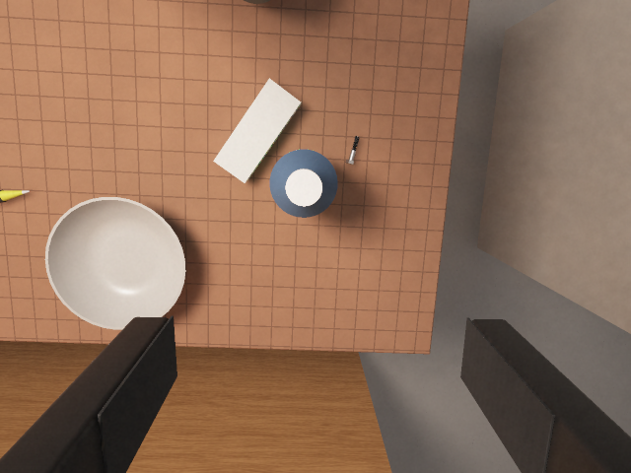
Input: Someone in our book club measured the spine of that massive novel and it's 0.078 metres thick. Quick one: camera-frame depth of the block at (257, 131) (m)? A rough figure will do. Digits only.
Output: 0.44
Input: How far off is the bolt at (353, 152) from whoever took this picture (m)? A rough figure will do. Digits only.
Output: 0.46
